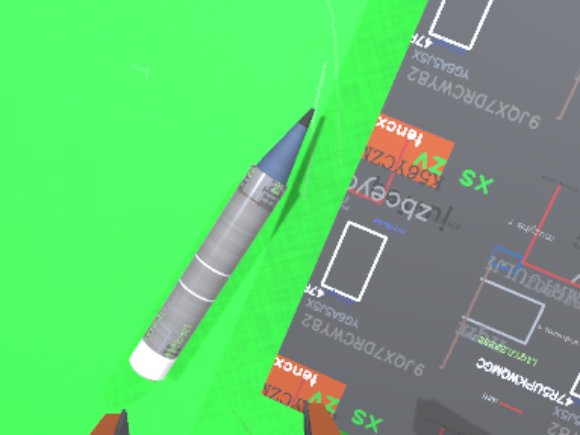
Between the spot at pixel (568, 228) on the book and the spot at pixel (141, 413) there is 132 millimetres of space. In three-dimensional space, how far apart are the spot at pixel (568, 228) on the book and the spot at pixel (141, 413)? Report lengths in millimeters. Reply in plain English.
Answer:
It comes to 132 millimetres.
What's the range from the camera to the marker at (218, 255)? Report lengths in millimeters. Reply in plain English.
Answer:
Depth: 177 millimetres.
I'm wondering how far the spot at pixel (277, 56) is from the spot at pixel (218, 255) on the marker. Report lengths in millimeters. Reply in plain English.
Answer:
Straight line: 58 millimetres.
